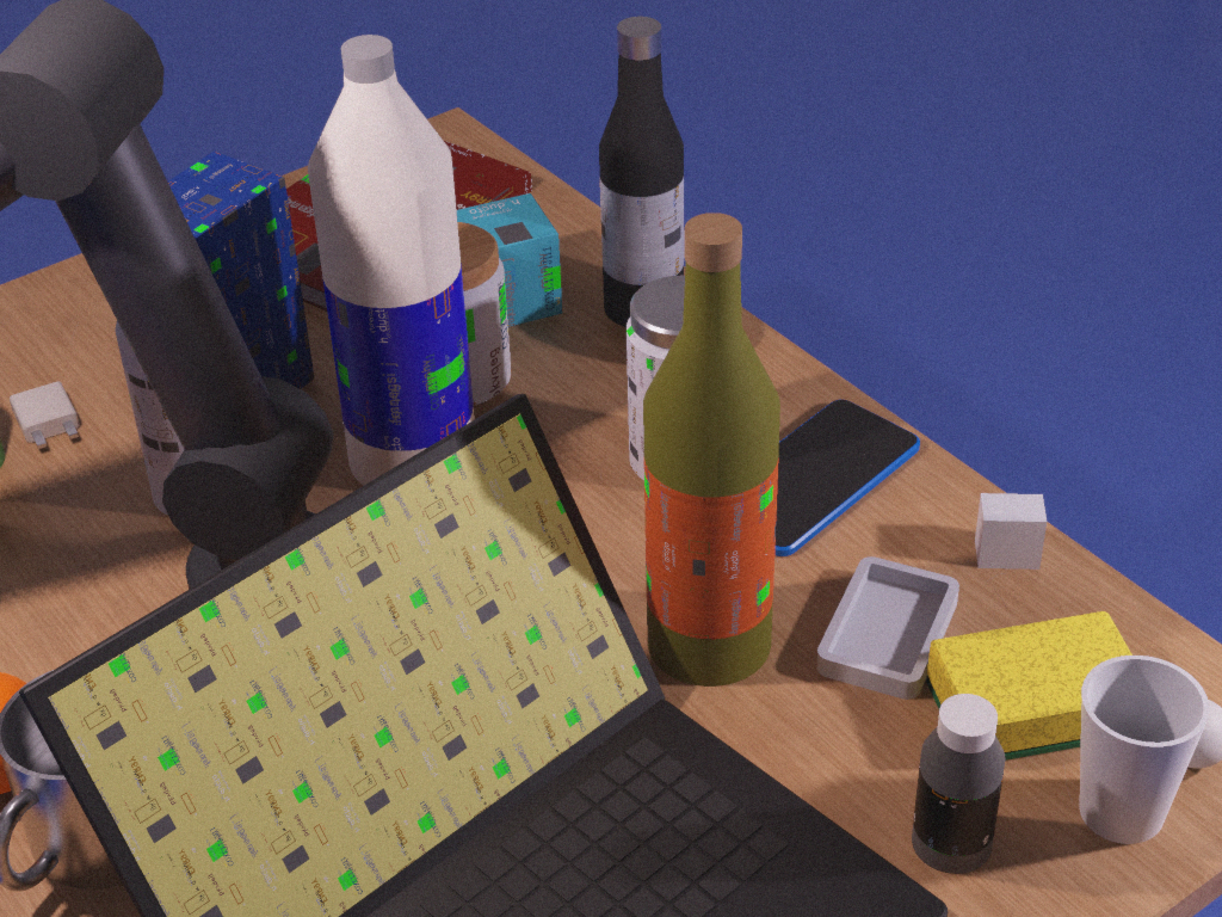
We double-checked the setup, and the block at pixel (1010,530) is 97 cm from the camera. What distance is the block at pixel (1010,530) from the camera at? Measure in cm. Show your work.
Depth = 97.0 cm, as given
There's nothing to calculate: the depth is 97.0 cm.
